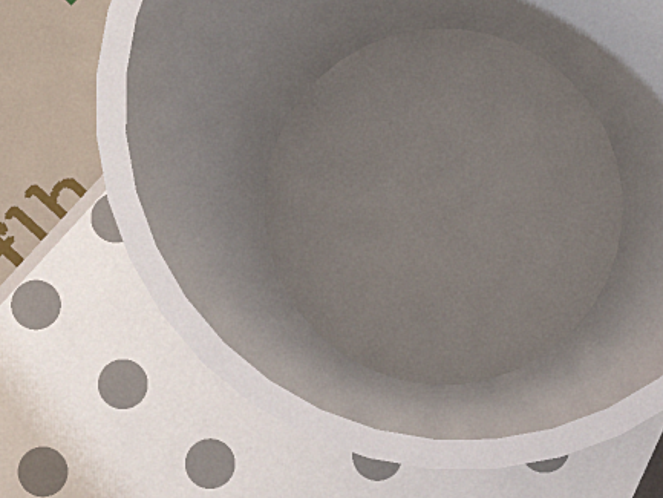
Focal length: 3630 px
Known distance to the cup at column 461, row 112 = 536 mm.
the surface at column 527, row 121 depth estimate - 536 mm.
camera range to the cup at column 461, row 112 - 536 mm.
